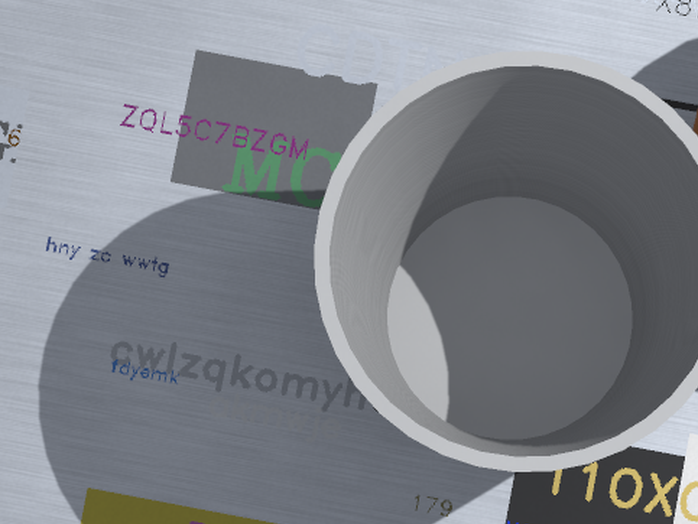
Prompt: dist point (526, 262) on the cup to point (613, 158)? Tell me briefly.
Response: About 56 mm, straight-line.

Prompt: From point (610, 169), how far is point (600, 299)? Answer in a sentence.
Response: It's about 49 mm.

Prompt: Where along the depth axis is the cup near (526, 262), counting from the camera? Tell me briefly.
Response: Estimated at 1124 mm.

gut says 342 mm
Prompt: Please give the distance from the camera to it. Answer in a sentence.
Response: It's roughly 1124 mm from the lens.

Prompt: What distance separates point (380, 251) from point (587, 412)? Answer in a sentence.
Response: They're about 60 mm apart.

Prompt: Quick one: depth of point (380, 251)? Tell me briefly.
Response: 1097 mm from the camera.

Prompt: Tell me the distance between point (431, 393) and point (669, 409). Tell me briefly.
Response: Around 105 mm.

